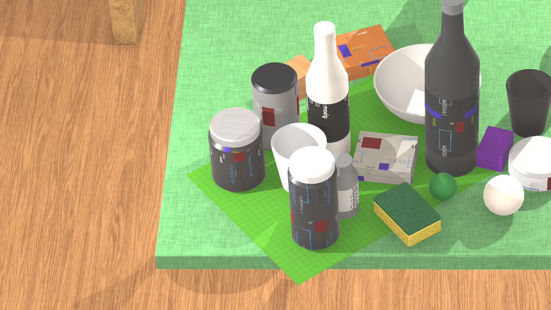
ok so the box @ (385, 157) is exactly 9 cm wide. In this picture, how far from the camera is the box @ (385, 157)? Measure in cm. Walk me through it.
Physical span ≈ 9.0 cm (given)
Opposite edges: (354, 154), (415, 161)
Span in pixels = √((415 - 354)² + (161 - 154)²) = 61 px
Focal length ≈ 2190 px
Depth = focal length × physical span / span in pixels = 2190 × 9.0 / 61 = 323.1 cm
